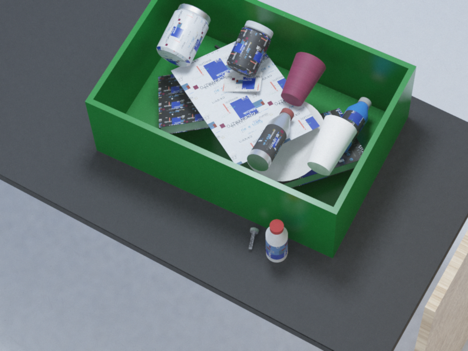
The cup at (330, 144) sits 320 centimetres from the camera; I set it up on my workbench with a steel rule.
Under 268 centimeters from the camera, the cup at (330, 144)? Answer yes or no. No.
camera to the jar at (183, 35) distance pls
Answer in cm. 332 centimeters.
